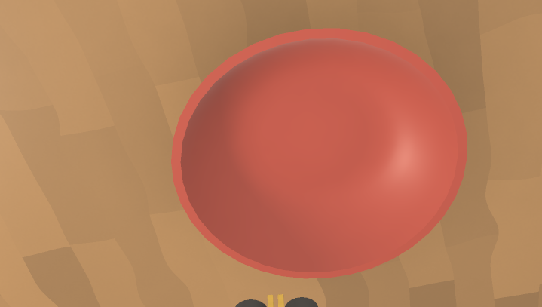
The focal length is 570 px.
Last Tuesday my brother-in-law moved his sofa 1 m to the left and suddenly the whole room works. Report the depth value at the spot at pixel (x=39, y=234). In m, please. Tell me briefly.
The depth is 0.227 m.
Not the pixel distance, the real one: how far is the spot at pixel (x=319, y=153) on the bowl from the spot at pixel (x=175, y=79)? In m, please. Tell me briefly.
It comes to 0.057 m.
